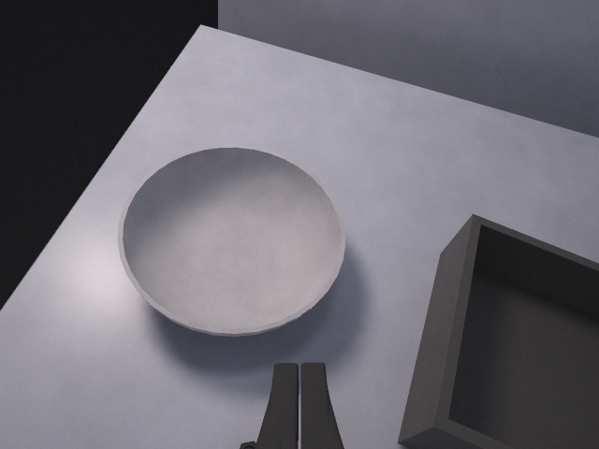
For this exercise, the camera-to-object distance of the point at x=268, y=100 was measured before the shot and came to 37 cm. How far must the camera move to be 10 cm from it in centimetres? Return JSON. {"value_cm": 27}
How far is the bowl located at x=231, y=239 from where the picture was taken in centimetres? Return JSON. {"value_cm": 28.5}
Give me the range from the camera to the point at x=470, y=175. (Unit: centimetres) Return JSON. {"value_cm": 35.6}
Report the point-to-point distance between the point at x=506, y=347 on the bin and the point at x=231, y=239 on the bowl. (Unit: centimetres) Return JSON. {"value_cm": 18.4}
